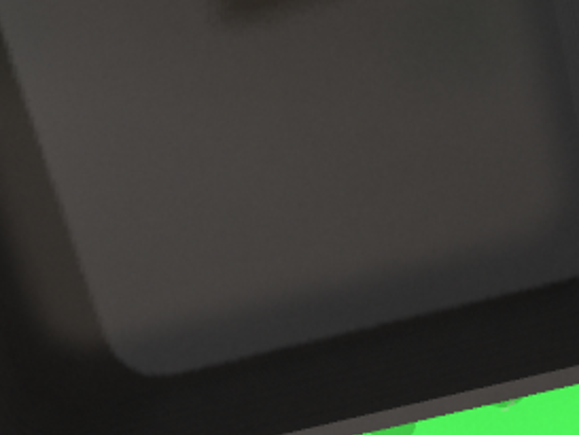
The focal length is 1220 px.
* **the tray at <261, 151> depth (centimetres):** 19.9
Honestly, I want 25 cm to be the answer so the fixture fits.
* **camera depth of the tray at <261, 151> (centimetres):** 19.9
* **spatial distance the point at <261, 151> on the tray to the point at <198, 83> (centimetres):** 1.5
